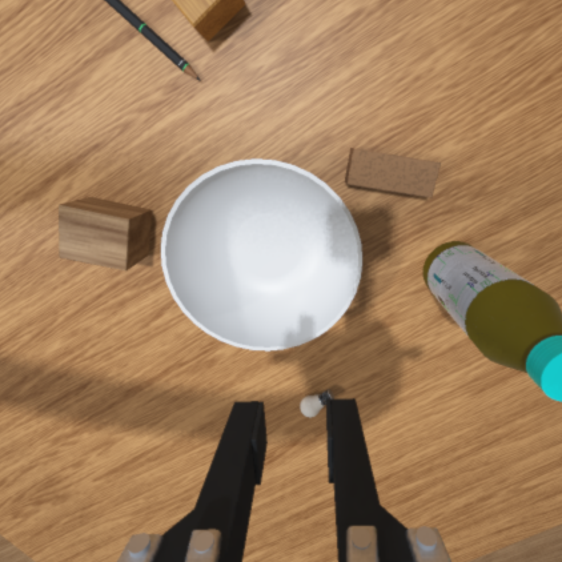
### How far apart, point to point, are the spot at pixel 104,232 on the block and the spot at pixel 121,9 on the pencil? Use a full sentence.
A straight line from the spot at pixel 104,232 on the block to the spot at pixel 121,9 on the pencil would be 6.1 inches long.

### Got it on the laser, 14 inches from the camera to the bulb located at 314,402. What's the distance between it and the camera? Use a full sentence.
The camera sees the bulb located at 314,402 at a depth of 14 inches.

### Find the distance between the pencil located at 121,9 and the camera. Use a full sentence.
The pencil located at 121,9 sits 10.2 inches from the camera.

